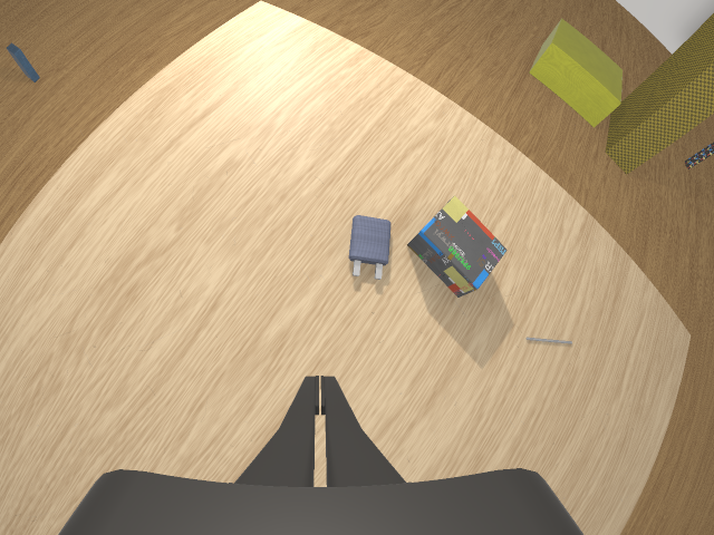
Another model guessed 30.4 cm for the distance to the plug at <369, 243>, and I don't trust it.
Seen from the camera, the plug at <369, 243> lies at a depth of 35.1 cm.
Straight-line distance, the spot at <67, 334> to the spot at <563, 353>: 55.9 cm.
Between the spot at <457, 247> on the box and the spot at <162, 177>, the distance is 31.8 cm.
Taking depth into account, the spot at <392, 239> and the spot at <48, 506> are 49 cm apart.
